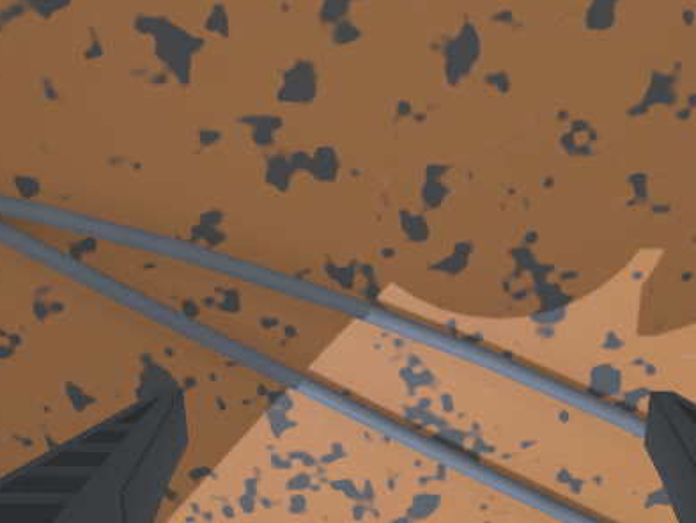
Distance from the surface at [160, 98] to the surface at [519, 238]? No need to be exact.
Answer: 0.08 m
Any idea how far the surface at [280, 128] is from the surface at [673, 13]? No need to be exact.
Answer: 0.08 m
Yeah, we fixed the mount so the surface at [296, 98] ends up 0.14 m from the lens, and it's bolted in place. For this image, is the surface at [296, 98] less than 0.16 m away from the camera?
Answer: yep
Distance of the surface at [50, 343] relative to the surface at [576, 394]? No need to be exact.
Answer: 0.11 m
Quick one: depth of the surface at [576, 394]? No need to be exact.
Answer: 0.15 m
